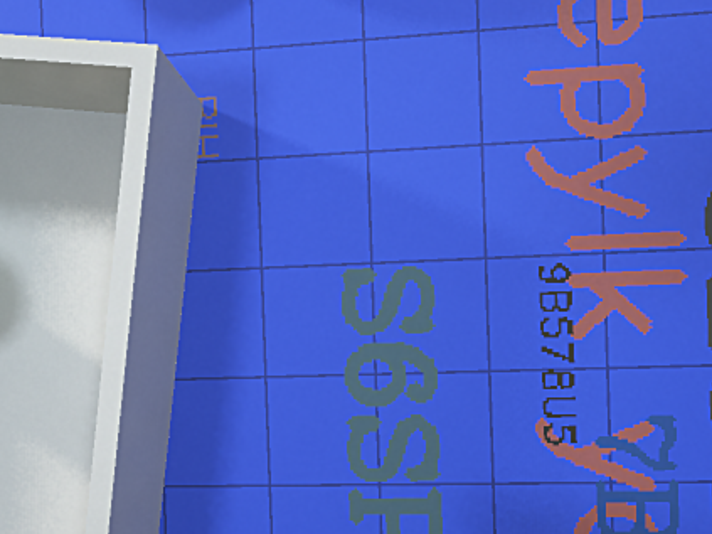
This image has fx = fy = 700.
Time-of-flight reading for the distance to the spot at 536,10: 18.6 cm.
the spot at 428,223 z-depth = 18.3 cm
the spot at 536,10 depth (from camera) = 18.6 cm
